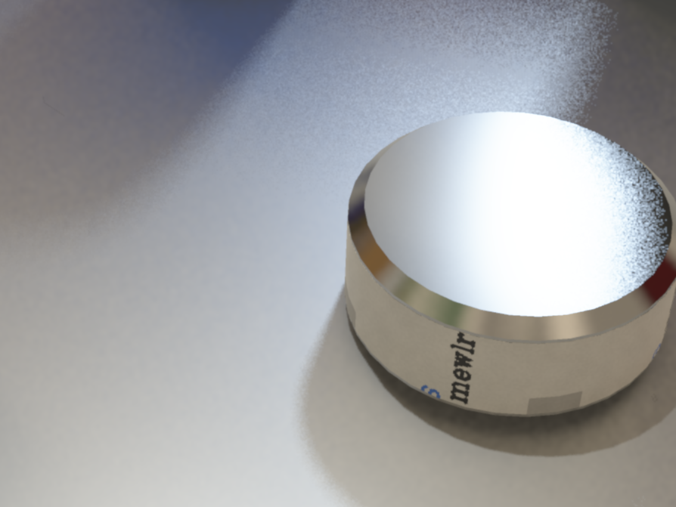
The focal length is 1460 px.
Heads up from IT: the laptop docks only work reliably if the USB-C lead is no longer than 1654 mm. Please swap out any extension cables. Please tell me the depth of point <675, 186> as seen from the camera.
428 mm.
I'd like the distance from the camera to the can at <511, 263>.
352 mm.
